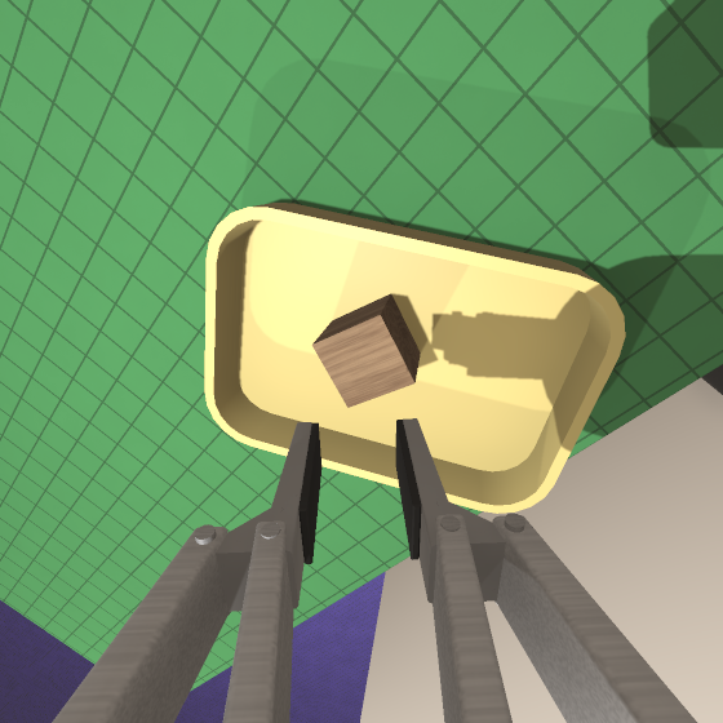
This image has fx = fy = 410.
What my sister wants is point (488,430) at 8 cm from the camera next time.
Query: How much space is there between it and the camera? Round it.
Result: About 31 cm
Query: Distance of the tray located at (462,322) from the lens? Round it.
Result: About 28 cm
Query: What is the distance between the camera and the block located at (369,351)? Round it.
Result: About 25 cm
